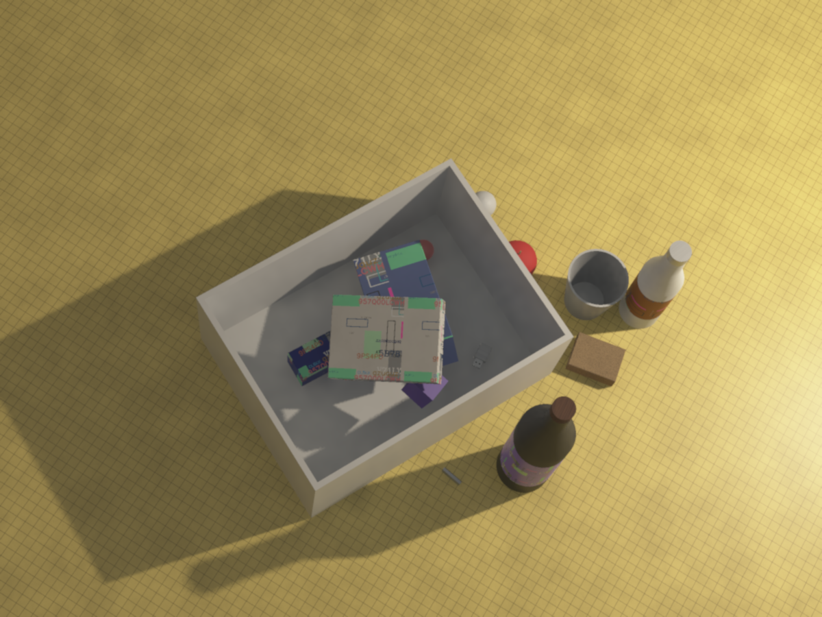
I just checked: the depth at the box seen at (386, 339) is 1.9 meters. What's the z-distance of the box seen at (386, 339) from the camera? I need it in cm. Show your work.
Depth = 190.0 cm (as stated)
So the depth is 190.0 cm.
